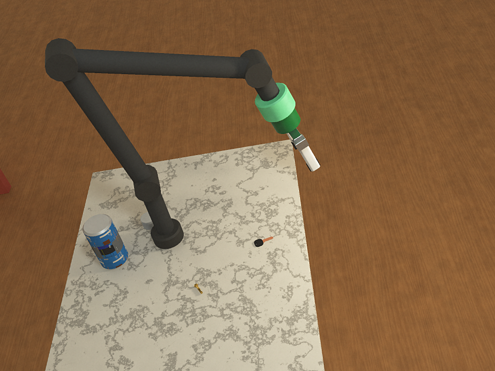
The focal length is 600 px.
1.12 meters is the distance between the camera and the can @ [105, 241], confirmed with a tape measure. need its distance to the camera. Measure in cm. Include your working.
Distance ~ 112.0 cm (as stated)
So the depth is 112.0 cm.
